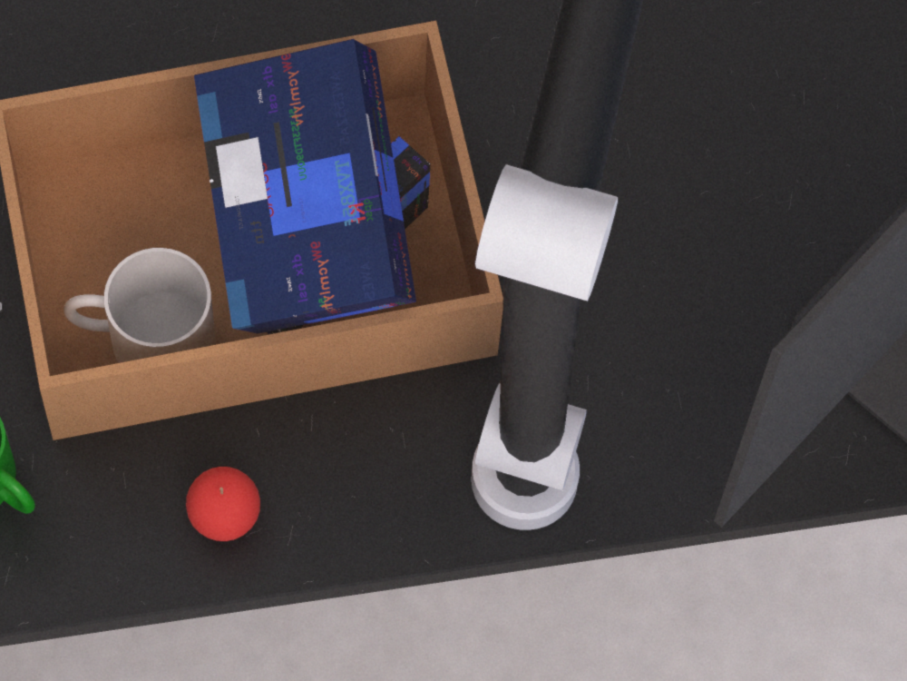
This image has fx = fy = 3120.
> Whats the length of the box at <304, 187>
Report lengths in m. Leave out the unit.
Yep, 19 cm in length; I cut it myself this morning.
0.19
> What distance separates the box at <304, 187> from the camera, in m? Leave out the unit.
2.19
